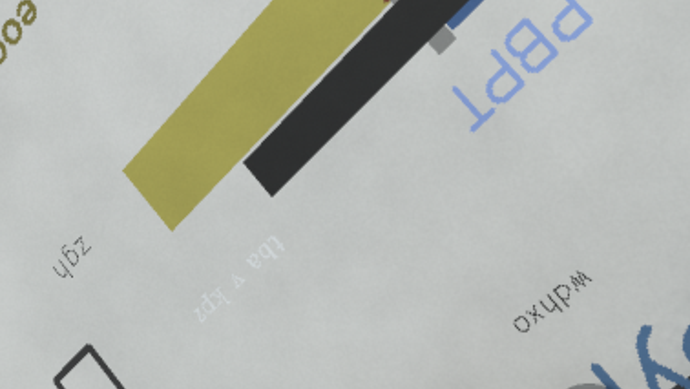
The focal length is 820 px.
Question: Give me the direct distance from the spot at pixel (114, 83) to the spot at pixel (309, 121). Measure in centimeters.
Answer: 4.9 cm

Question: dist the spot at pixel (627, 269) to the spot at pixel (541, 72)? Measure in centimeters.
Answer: 4 cm

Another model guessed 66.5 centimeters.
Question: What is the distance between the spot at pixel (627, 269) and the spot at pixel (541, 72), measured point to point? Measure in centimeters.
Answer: 4 cm

